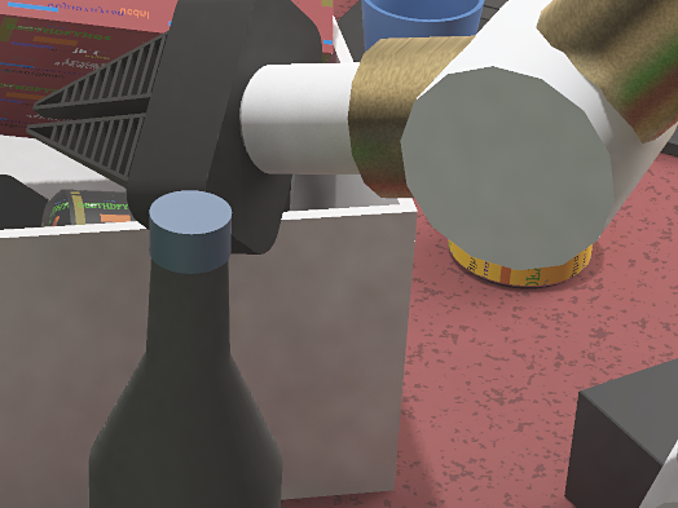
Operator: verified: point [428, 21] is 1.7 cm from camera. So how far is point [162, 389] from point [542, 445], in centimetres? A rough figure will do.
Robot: about 41 cm
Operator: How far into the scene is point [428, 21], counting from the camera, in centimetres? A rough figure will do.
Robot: It looks closer to 141 cm, so I'd double-check that 1.7 cm.
